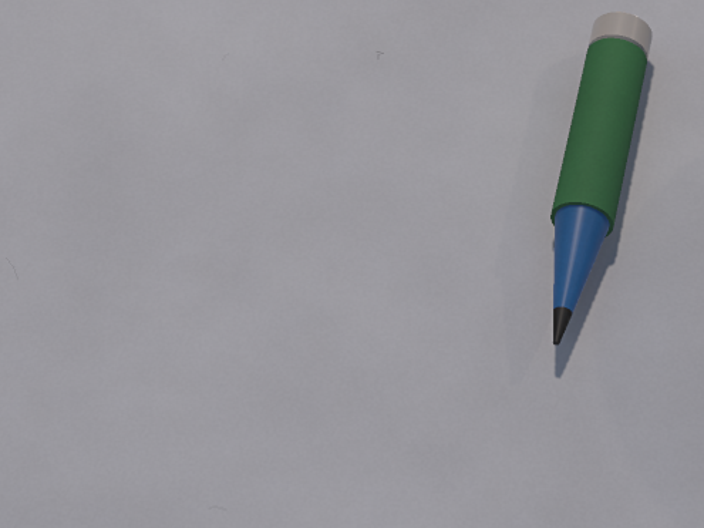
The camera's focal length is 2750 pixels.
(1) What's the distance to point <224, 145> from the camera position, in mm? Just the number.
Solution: 621
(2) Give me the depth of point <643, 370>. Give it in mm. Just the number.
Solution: 583
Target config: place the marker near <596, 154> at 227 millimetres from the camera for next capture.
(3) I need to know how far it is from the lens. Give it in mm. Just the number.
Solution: 598
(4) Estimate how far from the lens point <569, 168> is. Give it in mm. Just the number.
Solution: 599
